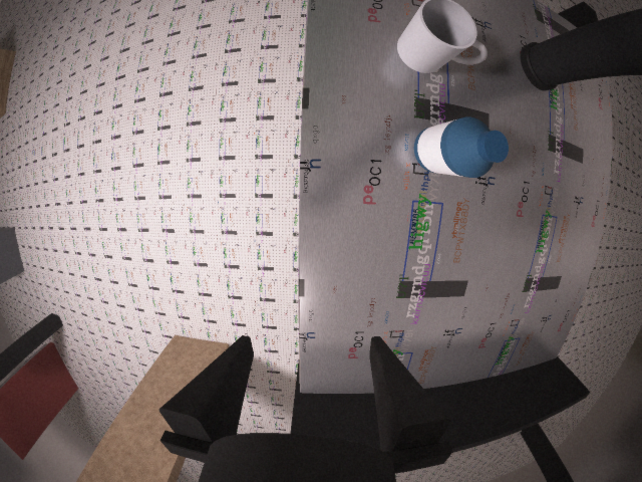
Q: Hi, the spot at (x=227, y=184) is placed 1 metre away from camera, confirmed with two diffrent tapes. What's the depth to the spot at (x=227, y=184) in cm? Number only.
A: 100
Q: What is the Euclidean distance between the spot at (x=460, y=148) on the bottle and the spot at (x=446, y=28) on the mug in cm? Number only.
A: 18.7
